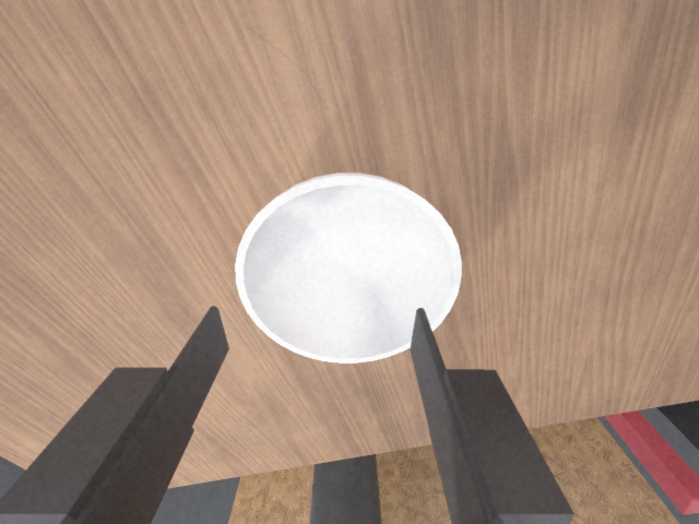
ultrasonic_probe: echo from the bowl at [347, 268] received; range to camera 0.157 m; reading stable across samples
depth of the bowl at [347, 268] 0.157 m
